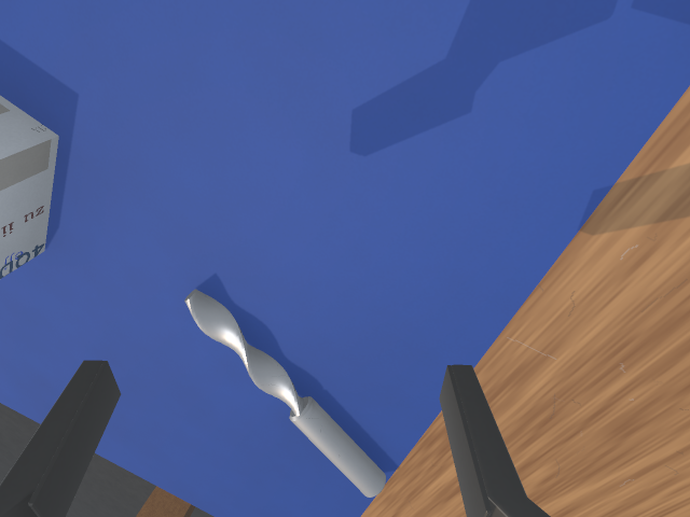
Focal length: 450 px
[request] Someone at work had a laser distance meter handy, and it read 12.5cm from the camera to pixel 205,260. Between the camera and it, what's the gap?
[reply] 12.5cm
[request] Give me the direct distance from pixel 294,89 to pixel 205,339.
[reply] 8.8cm
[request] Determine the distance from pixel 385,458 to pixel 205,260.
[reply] 8.7cm
